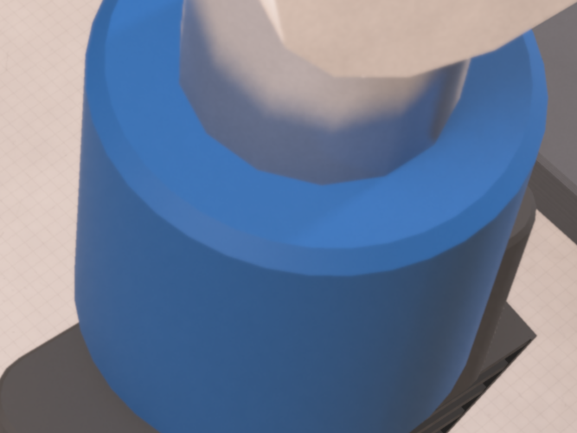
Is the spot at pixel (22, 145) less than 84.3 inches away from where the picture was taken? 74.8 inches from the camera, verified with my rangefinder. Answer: yes
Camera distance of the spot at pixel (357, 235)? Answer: about 14.1 inches
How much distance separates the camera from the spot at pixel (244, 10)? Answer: about 13.2 inches
